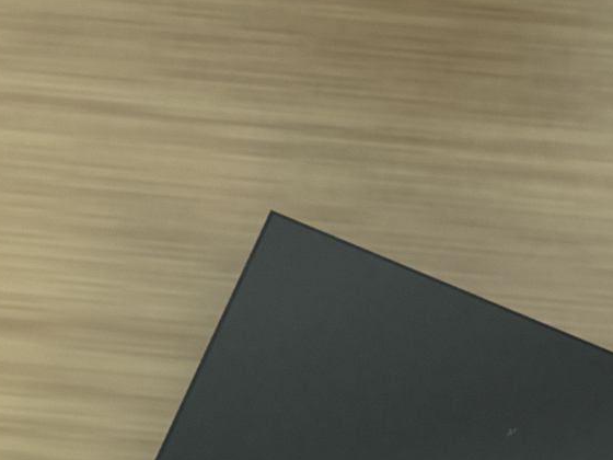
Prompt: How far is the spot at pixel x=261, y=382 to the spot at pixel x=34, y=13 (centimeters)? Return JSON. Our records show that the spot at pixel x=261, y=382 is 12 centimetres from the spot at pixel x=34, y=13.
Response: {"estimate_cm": 12}

